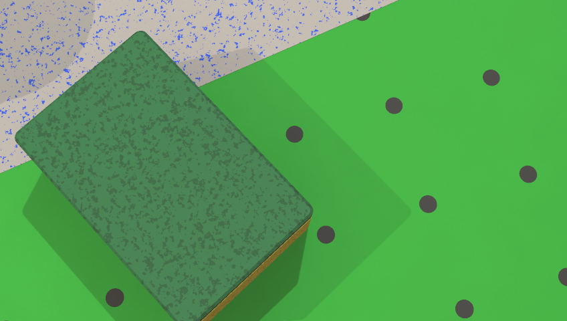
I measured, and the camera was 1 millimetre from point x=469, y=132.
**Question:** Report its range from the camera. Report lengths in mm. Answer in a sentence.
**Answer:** About 285 millimetres, going by the photo. Is 1 millimetre a typo?

